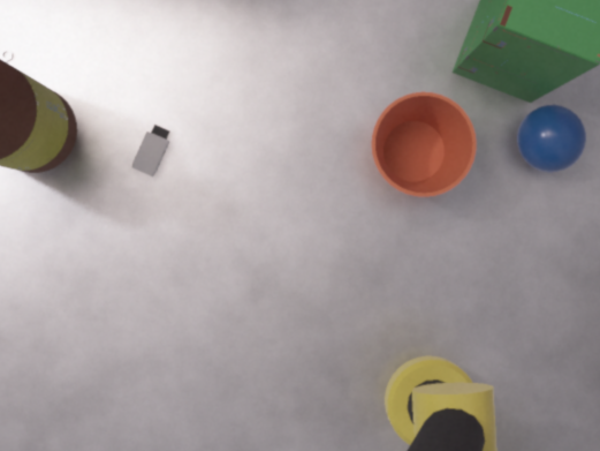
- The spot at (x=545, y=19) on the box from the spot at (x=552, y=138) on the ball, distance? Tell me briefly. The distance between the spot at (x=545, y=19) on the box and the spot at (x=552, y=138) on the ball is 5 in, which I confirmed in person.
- It's 5 in, as stated.
